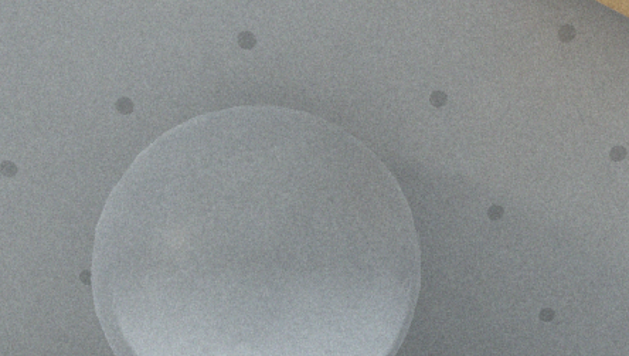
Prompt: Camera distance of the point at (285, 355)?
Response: It's roughly 0.134 m from the lens.

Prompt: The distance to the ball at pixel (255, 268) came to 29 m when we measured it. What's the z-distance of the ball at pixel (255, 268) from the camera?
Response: I think there's been a mix-up: it looks like 0.132 m, not 29 m.

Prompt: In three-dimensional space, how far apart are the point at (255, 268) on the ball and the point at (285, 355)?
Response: roughly 0.015 m

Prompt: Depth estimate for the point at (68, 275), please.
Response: Roughly 0.198 m.

